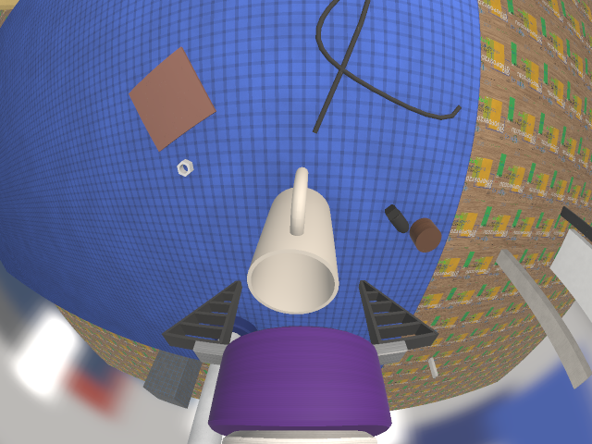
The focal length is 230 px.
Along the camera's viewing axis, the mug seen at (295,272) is 8.7 in out.
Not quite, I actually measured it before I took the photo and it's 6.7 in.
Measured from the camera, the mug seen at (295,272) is 6.7 in away.
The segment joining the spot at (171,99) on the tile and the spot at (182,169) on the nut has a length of 2.4 in.
